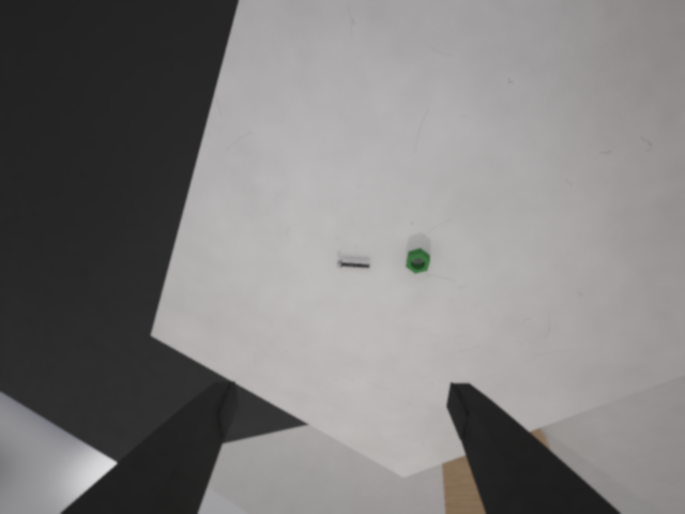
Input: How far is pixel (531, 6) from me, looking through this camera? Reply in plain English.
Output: I'd estimate 0.13 meters.
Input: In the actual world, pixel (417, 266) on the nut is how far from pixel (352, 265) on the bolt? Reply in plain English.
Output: Roughly 0.051 meters.
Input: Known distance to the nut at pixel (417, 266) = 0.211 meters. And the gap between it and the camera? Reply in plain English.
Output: The camera is 0.211 meters from the nut at pixel (417, 266).
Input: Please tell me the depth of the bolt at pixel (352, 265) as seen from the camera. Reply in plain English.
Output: The depth is 0.223 meters.
